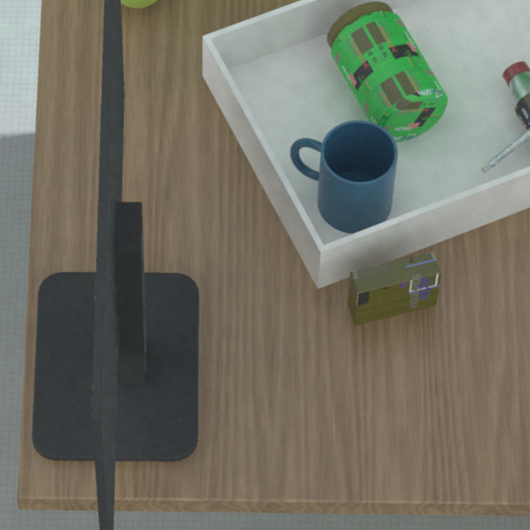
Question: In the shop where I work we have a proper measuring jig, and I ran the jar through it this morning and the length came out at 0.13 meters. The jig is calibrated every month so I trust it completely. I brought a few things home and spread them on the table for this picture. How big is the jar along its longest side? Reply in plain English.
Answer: It's 0.13 meters, as stated.

